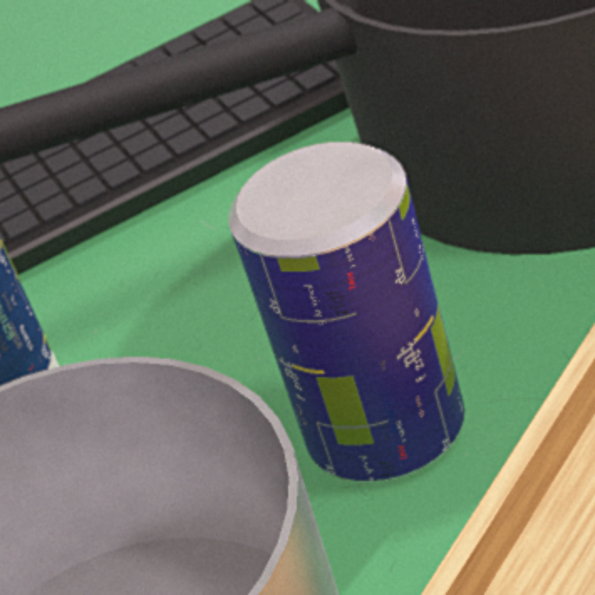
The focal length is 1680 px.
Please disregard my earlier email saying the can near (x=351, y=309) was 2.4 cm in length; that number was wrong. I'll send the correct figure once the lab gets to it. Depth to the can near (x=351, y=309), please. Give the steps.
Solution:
True size: about 13.2 cm
Opposite edges: (300, 150), (408, 475)
Apparent size = sqrt((408 - 300)^2 + (475 - 150)^2) = 342 px
Depth = focal length * true size / apparent size = 1680 * 13.2 / 342 = 64.8 cm
